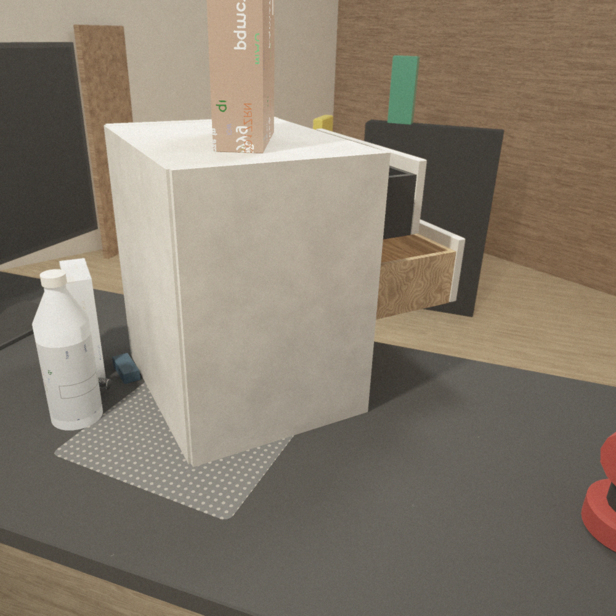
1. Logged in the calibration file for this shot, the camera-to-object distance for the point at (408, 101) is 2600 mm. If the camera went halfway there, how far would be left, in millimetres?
1300 mm
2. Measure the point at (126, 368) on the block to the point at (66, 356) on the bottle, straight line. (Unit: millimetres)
Roughly 161 mm
